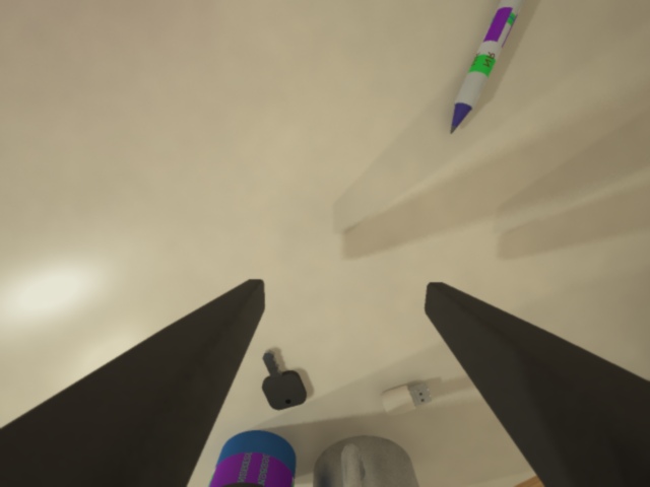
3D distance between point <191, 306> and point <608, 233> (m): 0.249
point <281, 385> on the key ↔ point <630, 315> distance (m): 0.226
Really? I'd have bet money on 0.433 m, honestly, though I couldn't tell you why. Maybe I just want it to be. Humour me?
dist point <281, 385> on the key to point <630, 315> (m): 0.226
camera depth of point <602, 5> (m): 0.118
